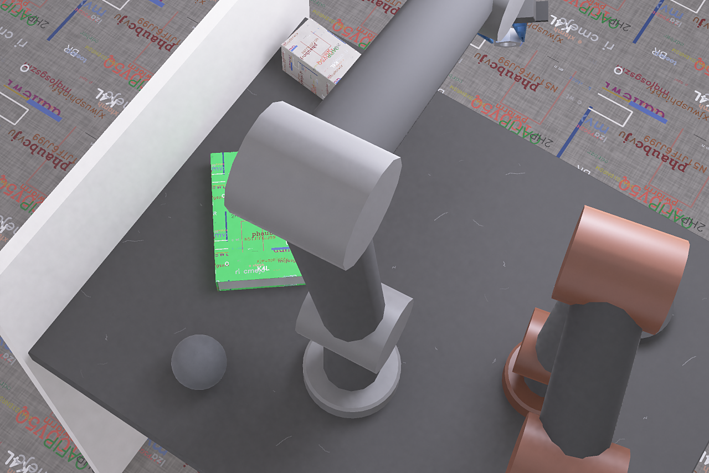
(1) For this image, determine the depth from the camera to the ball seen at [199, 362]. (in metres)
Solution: 1.5 metres
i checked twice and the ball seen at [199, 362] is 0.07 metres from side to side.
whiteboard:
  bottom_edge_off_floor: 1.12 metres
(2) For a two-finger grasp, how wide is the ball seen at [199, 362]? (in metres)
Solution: 0.07 metres
